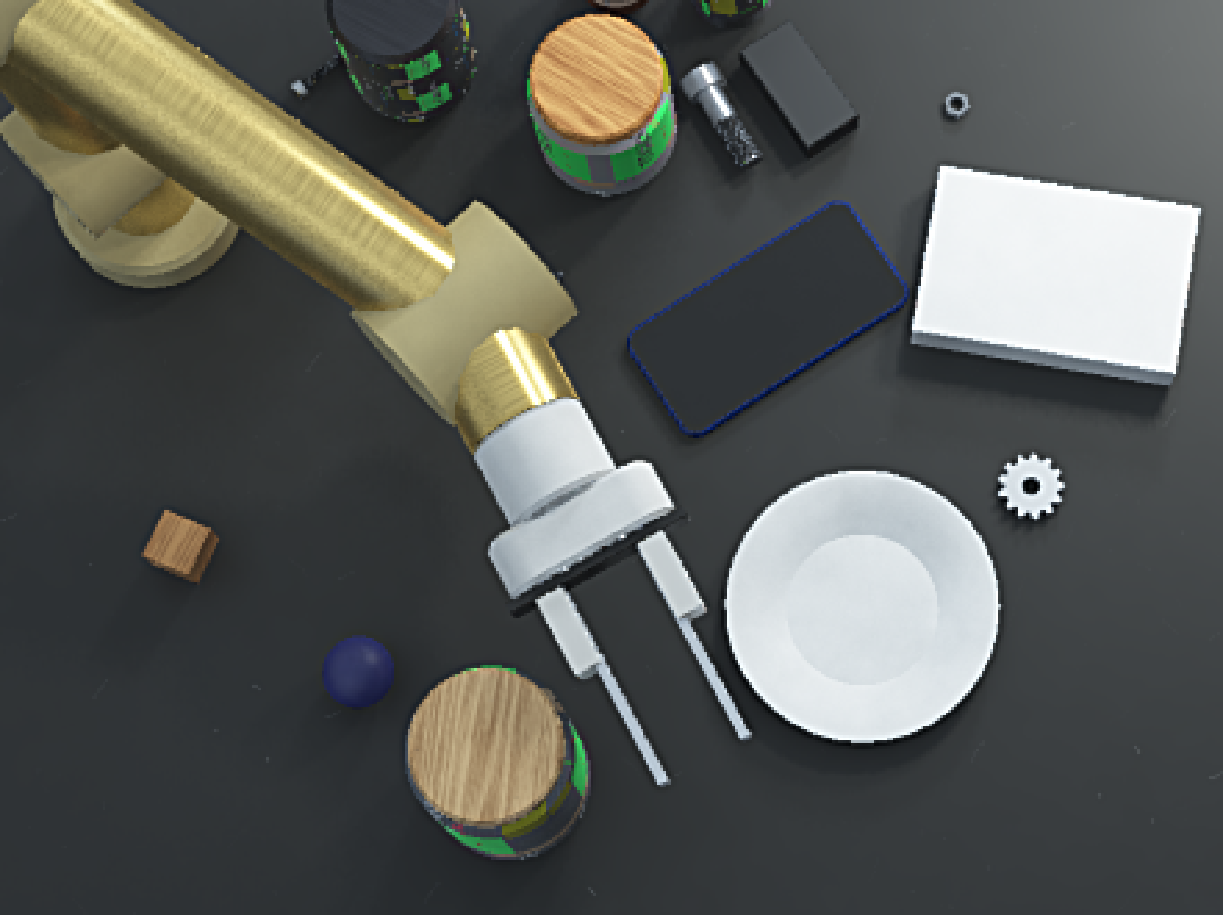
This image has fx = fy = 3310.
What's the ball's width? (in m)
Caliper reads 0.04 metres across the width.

0.04 metres

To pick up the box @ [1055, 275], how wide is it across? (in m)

~0.11 metres

